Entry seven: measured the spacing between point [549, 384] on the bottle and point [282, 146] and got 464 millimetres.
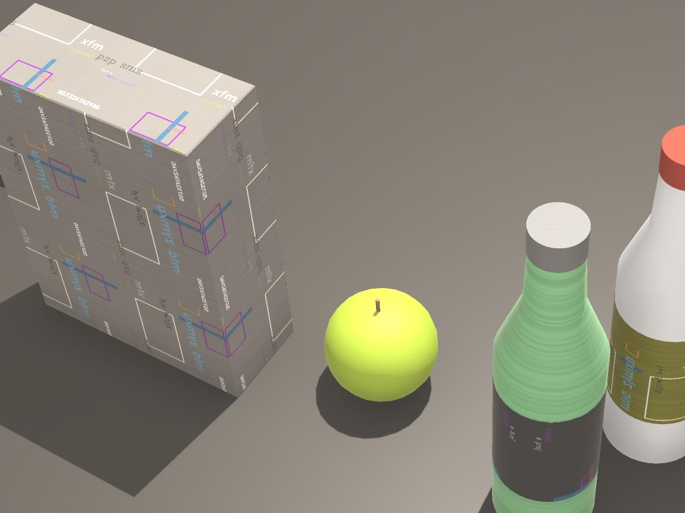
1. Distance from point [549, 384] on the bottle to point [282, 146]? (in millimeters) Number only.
464
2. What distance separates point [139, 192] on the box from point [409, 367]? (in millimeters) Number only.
222
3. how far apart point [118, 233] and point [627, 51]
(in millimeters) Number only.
531
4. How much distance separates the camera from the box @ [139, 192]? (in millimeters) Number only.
924
